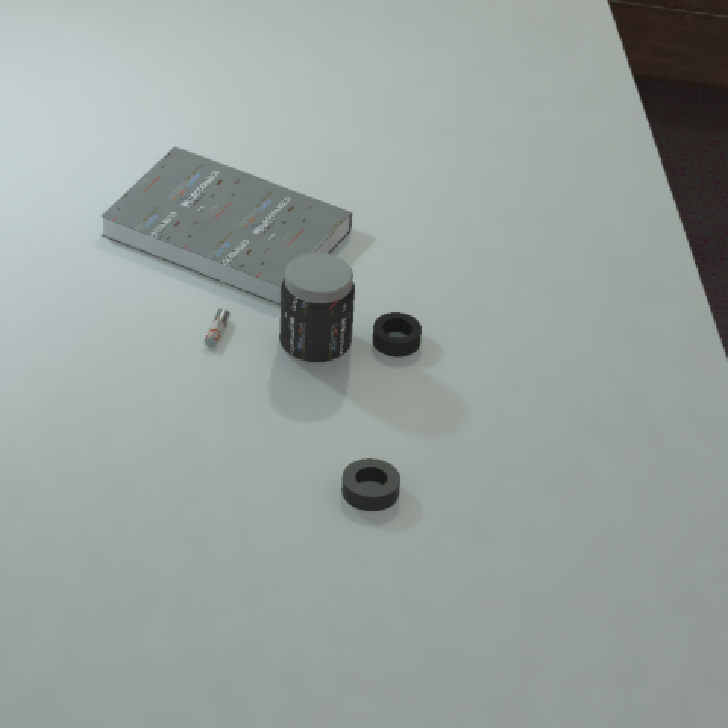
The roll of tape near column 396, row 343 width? Around 0.05 metres across.
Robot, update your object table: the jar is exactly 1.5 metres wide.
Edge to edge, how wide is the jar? That 1.5 metres doesn't fit this picture. I'd estimate 0.07 metres.
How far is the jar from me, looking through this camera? I'd estimate 3.26 metres.
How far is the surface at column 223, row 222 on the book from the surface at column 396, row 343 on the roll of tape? Roughly 0.26 metres in a straight line.
